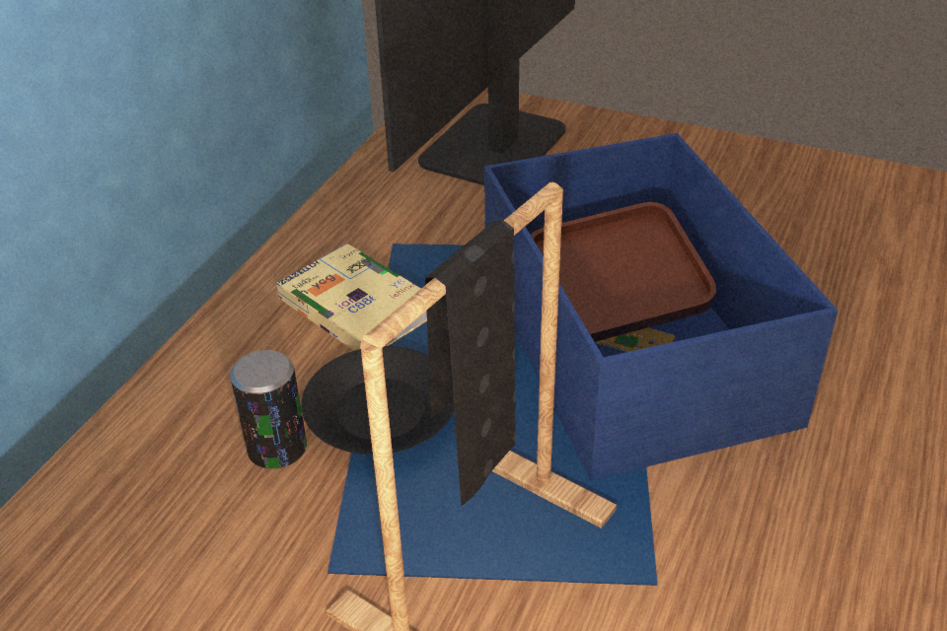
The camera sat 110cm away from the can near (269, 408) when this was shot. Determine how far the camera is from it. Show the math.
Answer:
Distance = 110.0 cm (as stated)
There's nothing to calculate: the depth is 110.0 cm.
